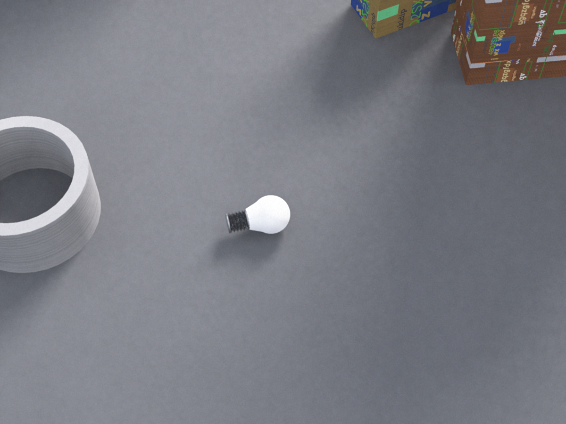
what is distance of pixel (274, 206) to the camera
Approximately 0.615 meters.

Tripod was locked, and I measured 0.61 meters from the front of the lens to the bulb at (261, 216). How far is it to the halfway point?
0.305 meters.

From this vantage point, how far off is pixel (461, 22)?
Approximately 0.689 meters.

